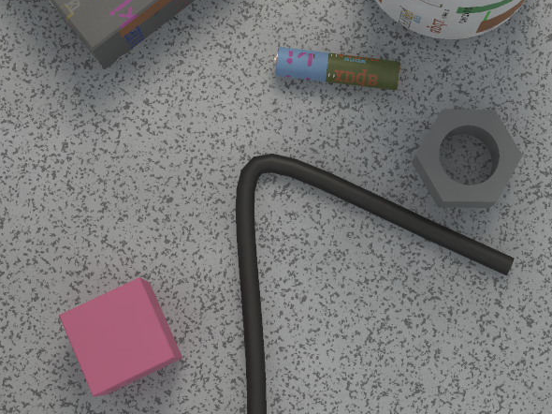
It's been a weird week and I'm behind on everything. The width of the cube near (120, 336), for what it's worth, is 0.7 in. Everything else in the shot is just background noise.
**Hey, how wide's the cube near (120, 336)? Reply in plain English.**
The stated value is 0.7 in.

